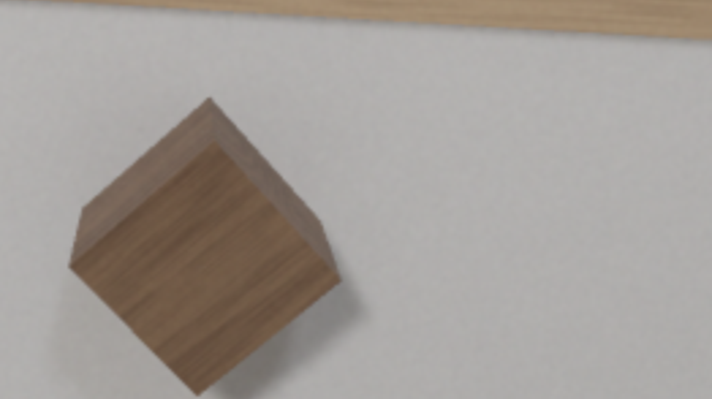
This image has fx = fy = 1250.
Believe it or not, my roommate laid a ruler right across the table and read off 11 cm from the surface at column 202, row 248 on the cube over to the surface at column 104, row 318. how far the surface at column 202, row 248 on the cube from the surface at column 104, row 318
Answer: 11 cm
